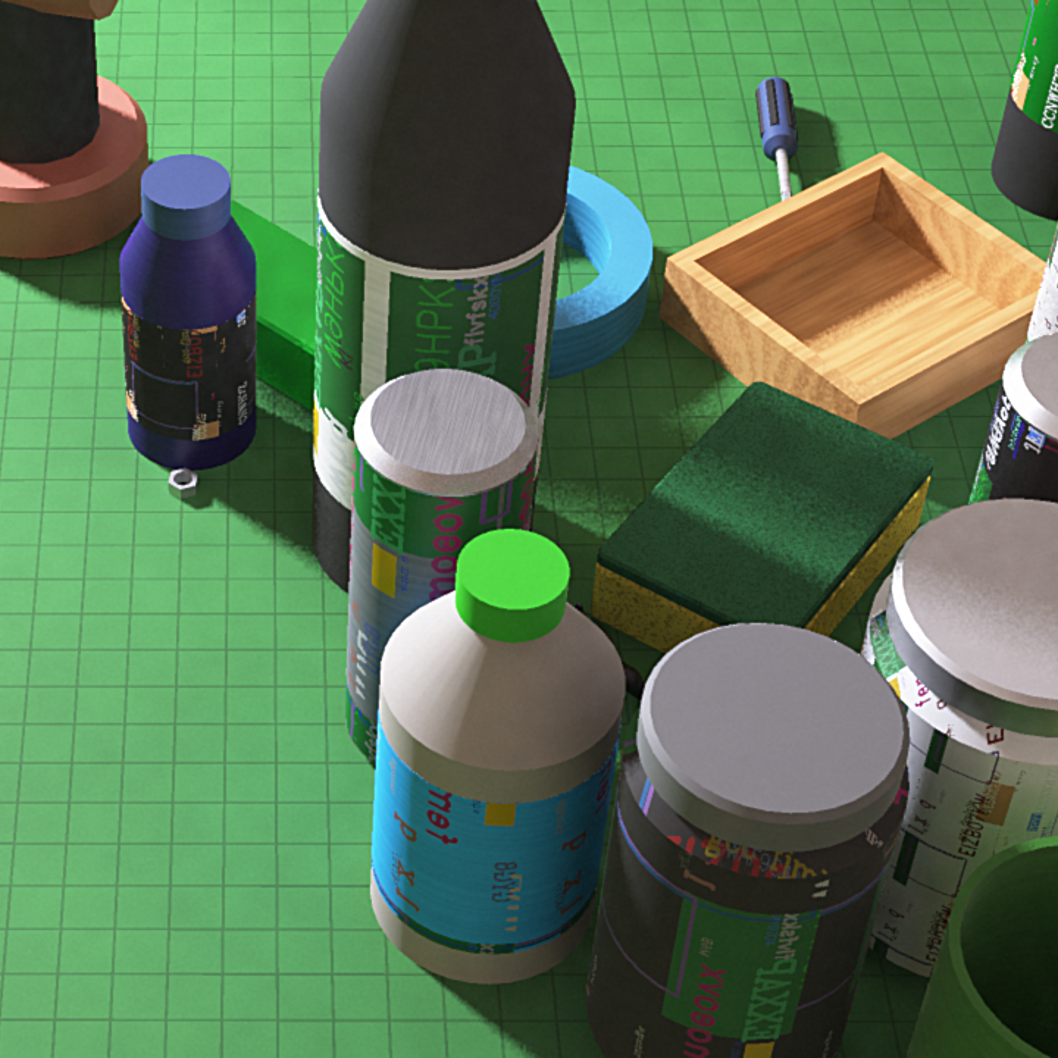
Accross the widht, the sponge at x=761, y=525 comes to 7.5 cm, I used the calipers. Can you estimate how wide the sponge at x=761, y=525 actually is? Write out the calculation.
Physical span = 7.5 cm (from the question)
Answer: 7.5 cm
